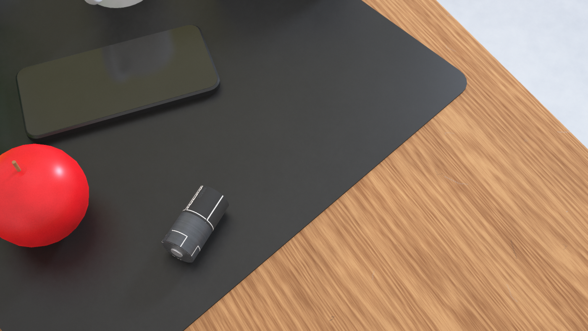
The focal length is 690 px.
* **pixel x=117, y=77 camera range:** 0.577 metres.
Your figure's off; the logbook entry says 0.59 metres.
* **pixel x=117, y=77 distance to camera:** 0.59 metres.
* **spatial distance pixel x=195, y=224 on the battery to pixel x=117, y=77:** 0.17 metres.
